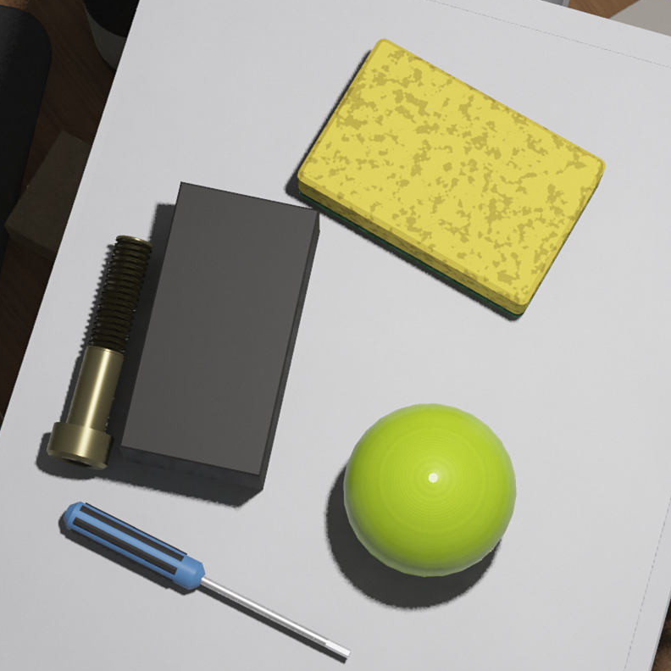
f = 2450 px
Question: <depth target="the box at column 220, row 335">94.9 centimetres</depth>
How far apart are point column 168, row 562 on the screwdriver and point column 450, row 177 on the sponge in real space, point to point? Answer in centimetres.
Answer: 18.9 centimetres.

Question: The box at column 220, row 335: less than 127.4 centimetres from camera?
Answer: Yes.

